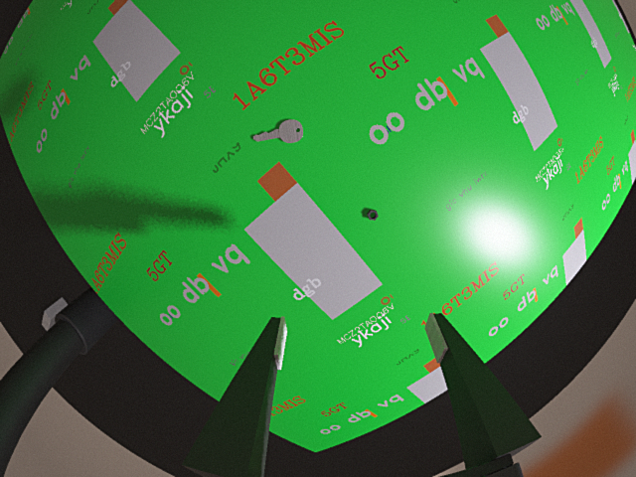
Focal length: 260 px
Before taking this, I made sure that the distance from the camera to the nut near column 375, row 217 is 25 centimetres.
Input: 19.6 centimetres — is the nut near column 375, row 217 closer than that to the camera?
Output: Nope
